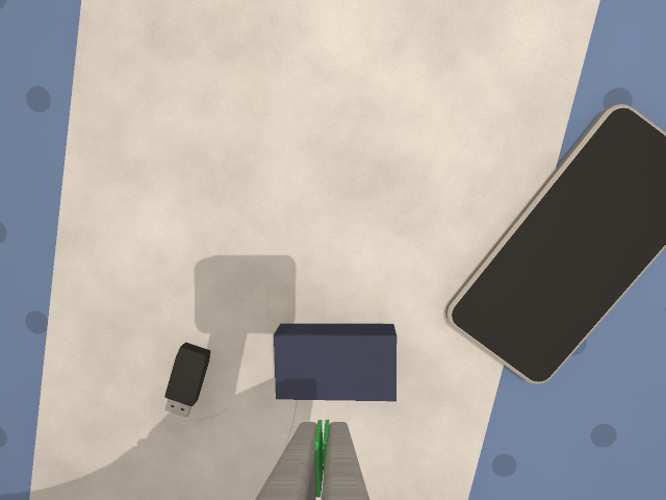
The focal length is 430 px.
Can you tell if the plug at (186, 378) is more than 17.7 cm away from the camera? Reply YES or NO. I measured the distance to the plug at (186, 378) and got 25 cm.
YES
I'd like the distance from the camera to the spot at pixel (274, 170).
24 cm
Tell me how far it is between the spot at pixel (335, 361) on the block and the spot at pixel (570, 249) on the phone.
13.8 cm
